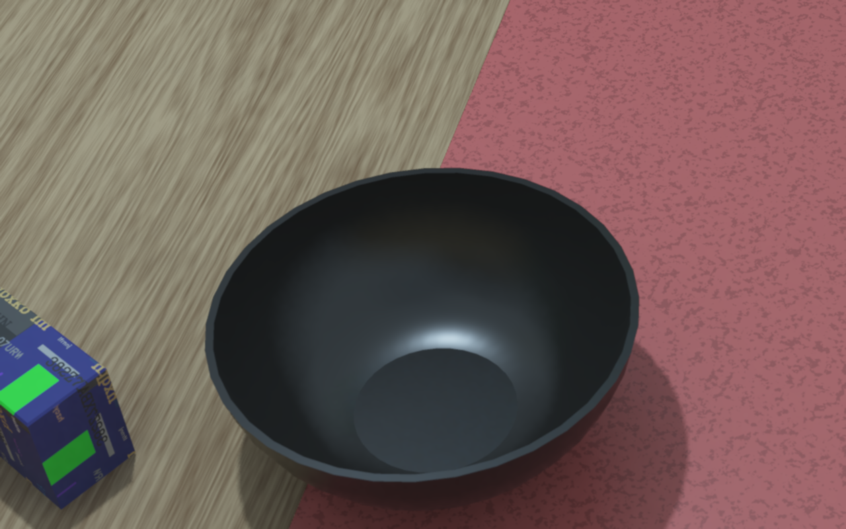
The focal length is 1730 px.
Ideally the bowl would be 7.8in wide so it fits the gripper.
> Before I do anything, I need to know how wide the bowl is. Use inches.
It measures about 6in.
